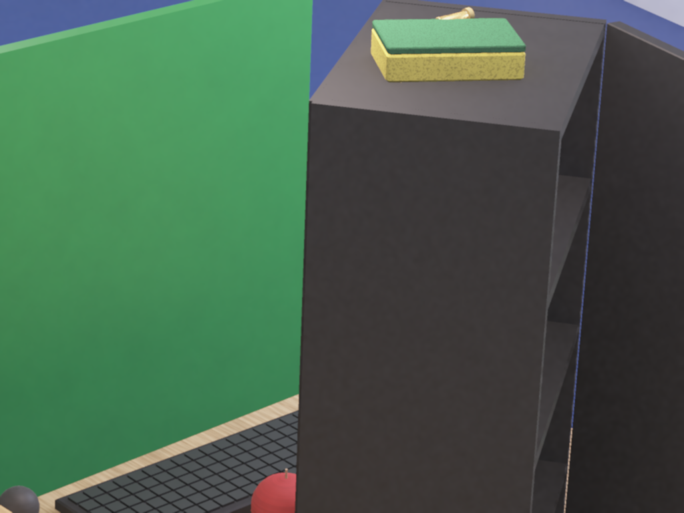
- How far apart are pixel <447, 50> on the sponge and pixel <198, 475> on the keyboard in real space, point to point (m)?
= 0.74
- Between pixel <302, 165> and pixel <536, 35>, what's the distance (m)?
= 0.88
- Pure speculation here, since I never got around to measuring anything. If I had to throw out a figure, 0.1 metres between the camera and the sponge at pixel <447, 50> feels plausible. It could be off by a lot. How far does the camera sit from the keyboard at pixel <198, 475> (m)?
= 2.47
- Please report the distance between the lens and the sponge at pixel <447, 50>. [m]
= 1.89
